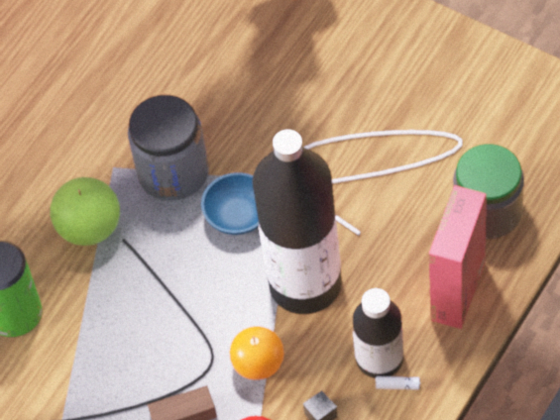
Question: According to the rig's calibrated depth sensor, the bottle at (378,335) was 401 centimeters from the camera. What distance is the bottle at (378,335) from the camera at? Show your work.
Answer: Distance = 401.0 cm, as given
No estimate is needed, so the answer is 401.0 cm.
